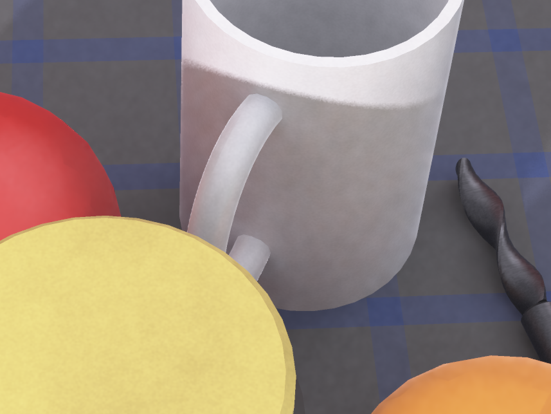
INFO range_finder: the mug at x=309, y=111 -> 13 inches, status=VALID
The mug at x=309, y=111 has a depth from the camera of 13 inches.
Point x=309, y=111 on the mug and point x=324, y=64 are 0.5 inches apart.
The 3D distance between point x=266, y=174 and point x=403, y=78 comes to 1.5 inches.
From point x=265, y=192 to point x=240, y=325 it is 3.6 inches.
